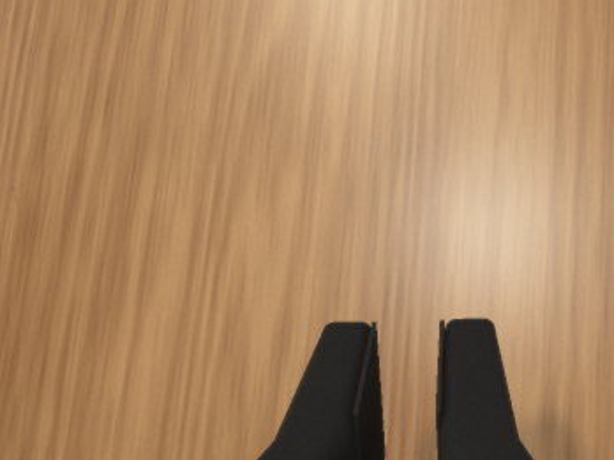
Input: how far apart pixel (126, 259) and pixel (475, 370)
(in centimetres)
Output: 9.1 cm
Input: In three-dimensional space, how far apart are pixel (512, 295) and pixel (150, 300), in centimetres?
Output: 7.2 cm
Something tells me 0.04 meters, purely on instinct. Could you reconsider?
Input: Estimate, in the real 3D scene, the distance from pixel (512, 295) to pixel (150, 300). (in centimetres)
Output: 7.2 cm
